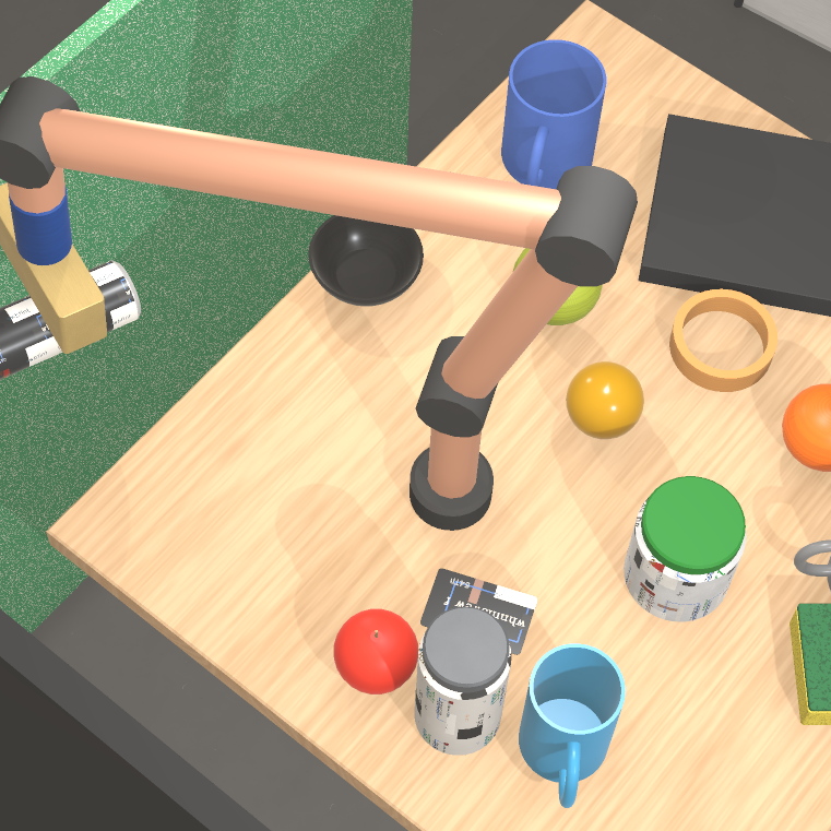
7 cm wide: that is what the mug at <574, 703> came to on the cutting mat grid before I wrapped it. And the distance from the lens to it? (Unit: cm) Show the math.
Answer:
Real span = 7.0 cm, as given
Edge pixels: (524, 709), (610, 738)
Apparent span = √((610 - 524)² + (738 - 709)²) = 91 px
Focal length ≈ 1920 px
Depth = focal length · real span / apparent span = 1920 · 7.0 / 91 = 147.7 cm
